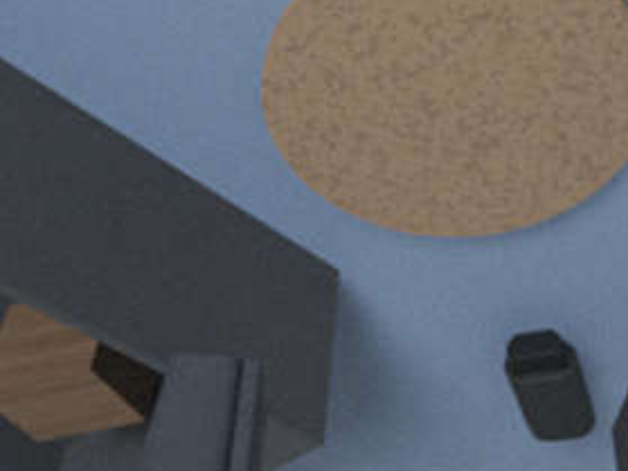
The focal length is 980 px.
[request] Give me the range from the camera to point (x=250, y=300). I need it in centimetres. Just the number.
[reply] 27.7
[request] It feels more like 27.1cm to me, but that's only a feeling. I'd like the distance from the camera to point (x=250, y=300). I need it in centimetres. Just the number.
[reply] 27.7
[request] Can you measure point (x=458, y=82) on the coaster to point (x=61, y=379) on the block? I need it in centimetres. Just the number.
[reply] 15
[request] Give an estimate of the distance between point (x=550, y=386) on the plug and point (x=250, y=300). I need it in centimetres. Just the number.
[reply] 11.1
